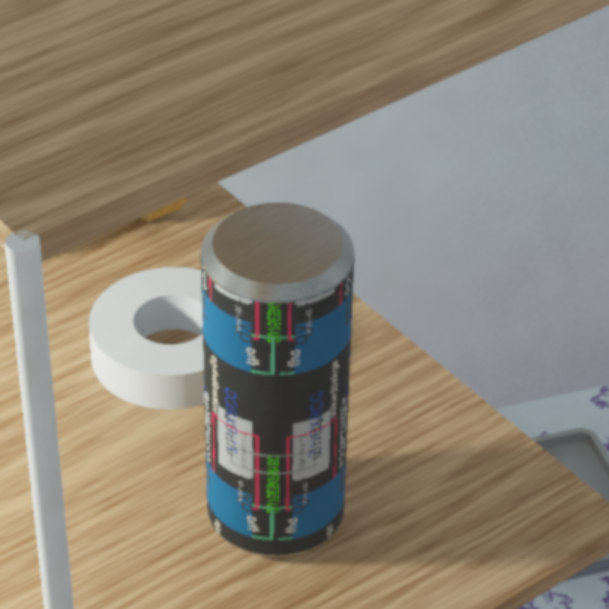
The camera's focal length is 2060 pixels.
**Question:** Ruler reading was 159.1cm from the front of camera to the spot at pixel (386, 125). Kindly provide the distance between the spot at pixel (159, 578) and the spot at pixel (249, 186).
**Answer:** Around 64.7cm

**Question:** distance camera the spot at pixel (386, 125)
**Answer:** 159.1cm

